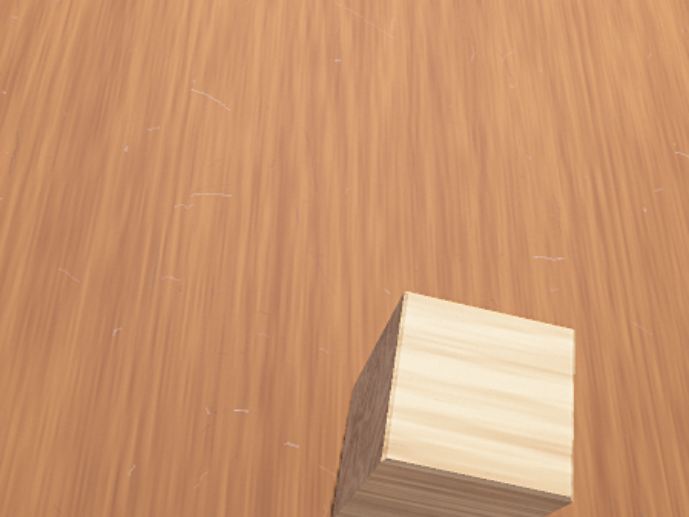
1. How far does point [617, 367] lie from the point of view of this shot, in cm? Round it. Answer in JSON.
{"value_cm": 31}
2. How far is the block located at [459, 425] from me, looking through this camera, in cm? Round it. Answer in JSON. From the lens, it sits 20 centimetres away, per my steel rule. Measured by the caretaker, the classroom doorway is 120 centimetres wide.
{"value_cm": 20}
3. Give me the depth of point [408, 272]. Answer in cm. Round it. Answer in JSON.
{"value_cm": 32}
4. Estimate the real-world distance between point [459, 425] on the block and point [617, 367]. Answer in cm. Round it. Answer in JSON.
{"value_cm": 14}
